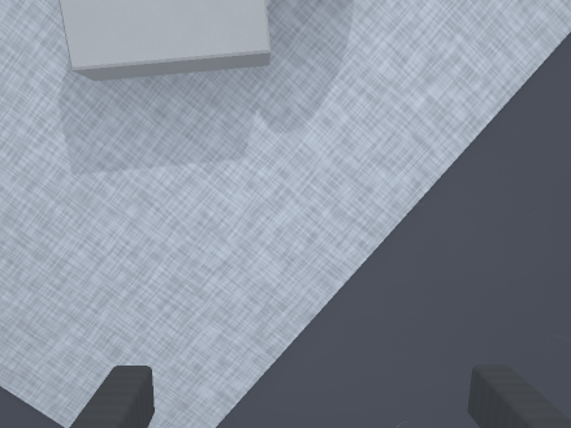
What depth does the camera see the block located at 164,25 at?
The camera is 0.166 meters from the block located at 164,25.
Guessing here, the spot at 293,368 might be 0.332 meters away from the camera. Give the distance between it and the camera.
0.227 meters from the camera.
